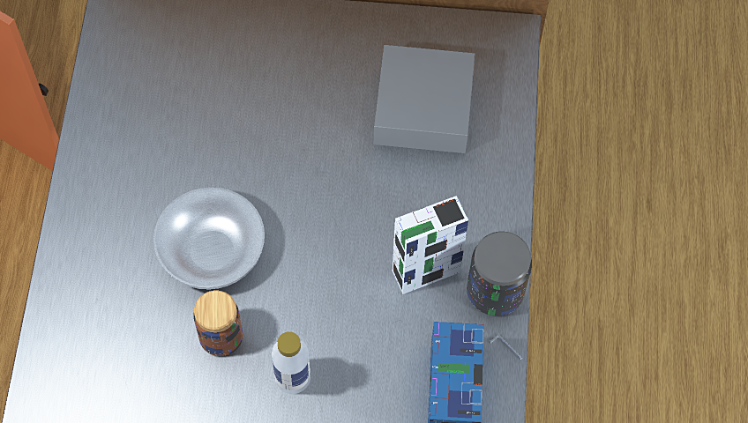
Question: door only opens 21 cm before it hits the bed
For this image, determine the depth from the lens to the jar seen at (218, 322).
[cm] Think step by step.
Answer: Actual size ≈ 5.9 cm
Opposite edges: (196, 327), (240, 319)
Size in pixels = √((240 - 196)² + (327 - 319)²) = 45 px
Focal length ≈ 1470 px
Depth = focal length · actual size / size in pixels = 1470 · 5.9 / 45 = 192.7 cm
